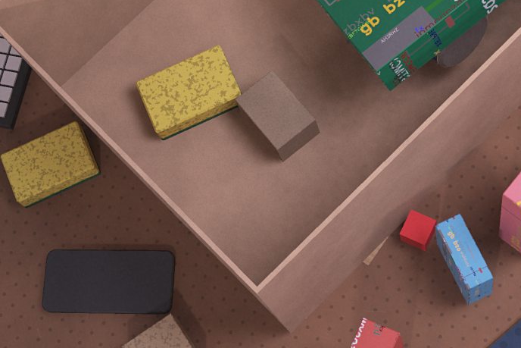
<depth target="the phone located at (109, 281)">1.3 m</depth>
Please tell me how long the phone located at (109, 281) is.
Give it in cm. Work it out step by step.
Distance = 130.0 cm (your figure)
Endpoints: (44, 280), (174, 282)
Apparent span = √((174 − 44)² + (282 − 280)²) = 130 px
Focal length ≈ 1220 px
Physical span = distance × apparent span / focal length = 130.0 × 130 / 1220 = 13.9 cm
